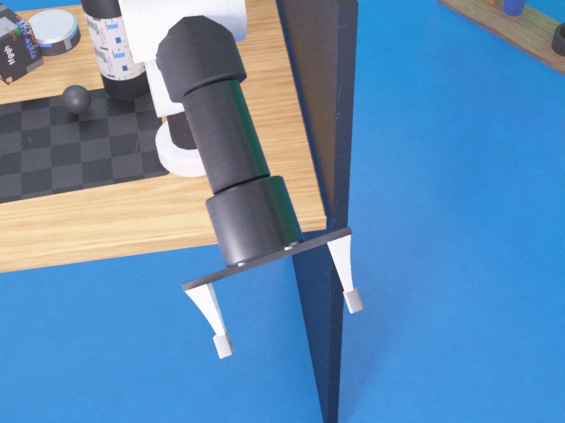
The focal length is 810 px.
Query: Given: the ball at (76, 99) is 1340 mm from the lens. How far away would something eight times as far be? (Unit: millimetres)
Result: 10720 mm
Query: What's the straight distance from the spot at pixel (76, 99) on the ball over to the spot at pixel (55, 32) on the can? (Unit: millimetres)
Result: 191 mm
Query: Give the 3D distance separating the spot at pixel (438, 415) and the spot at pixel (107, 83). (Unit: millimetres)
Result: 1072 mm
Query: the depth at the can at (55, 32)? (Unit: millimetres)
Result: 1456 mm
